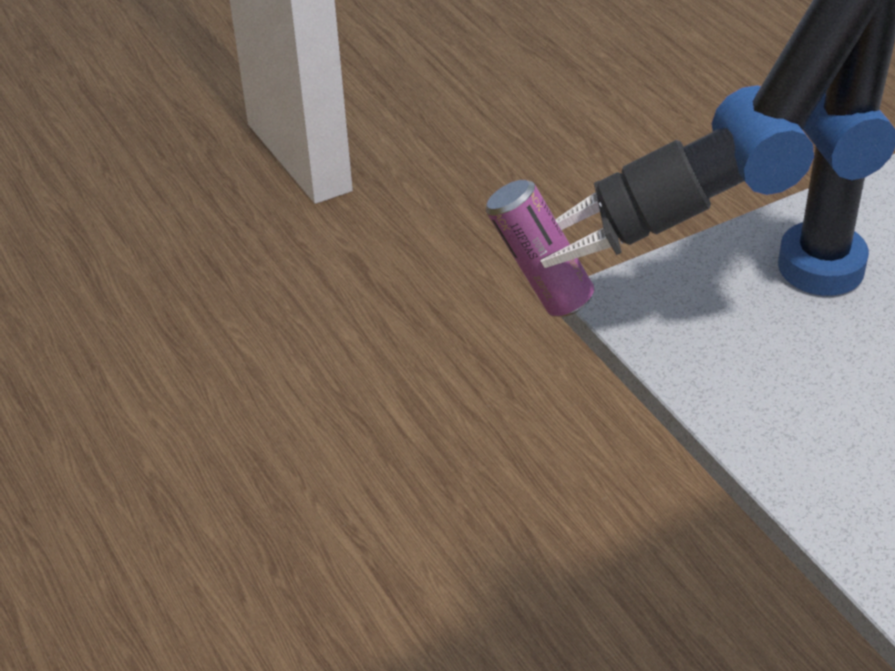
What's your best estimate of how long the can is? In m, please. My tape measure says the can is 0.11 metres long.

0.11 metres

